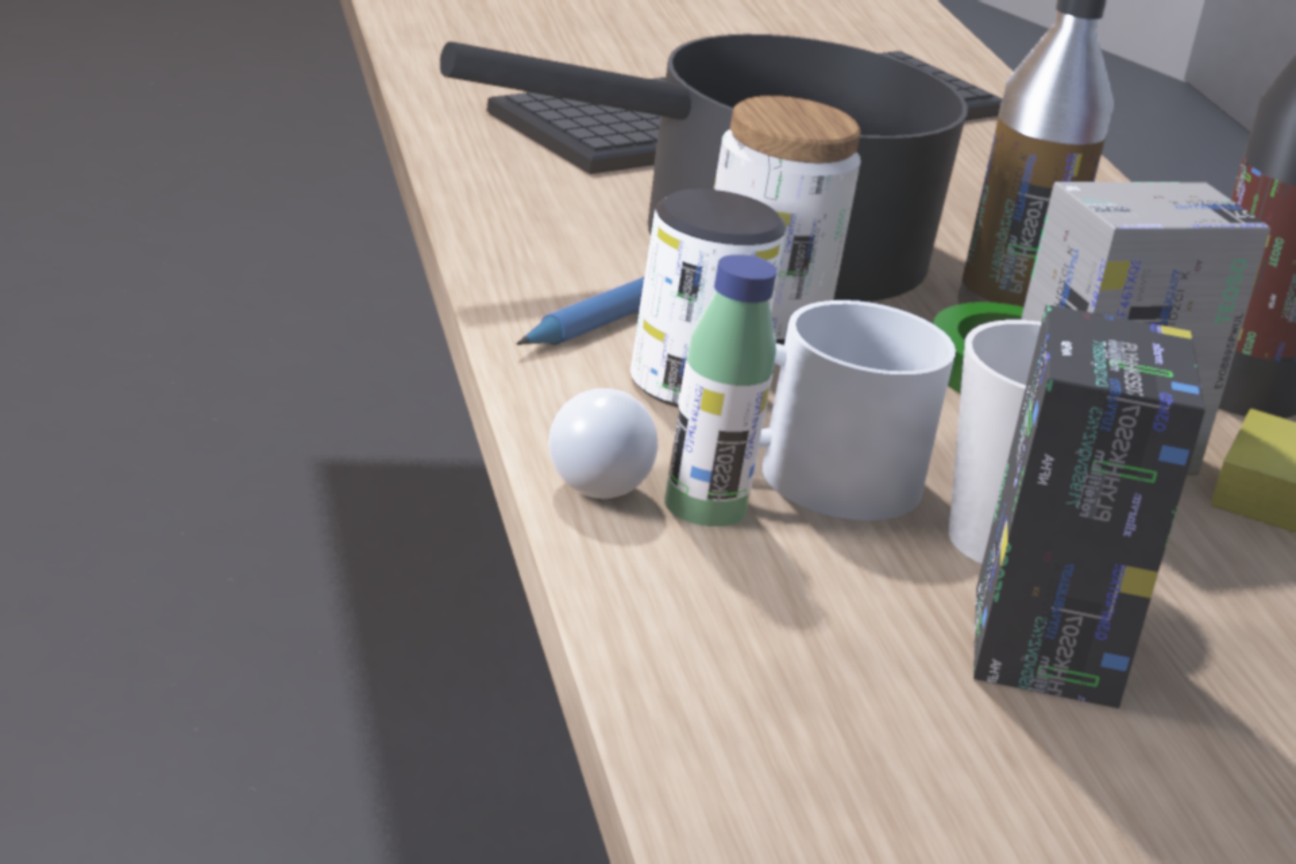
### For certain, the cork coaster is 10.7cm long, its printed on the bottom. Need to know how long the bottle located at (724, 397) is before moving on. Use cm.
~14.2cm

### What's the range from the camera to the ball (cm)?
~111.8cm

